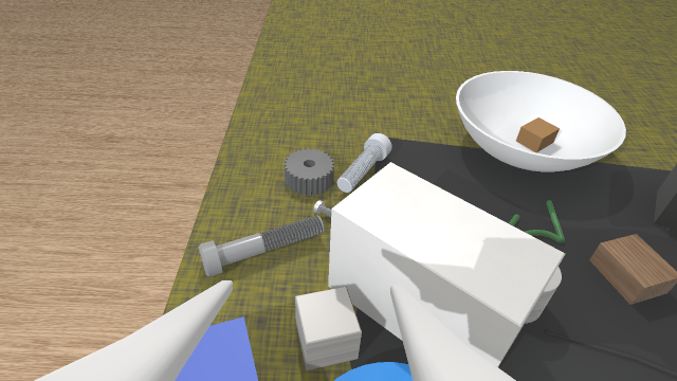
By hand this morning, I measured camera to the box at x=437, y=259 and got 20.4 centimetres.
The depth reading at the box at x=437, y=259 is 20.4 centimetres.
